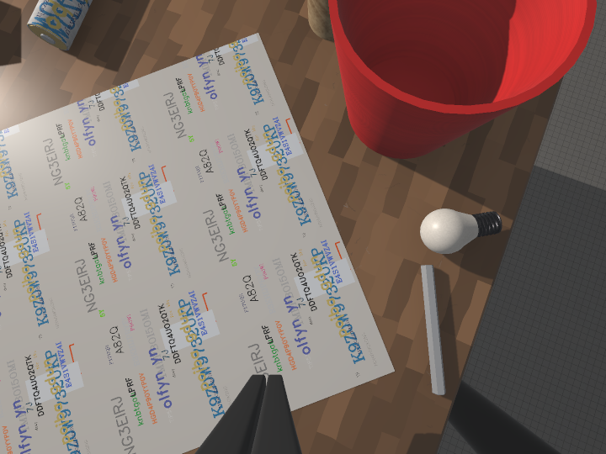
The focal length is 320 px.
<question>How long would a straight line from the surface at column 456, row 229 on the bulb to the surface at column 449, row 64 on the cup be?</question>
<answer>approx. 3.7 inches</answer>
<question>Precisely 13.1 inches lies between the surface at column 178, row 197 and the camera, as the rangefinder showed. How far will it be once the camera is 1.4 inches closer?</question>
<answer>11.7 inches</answer>
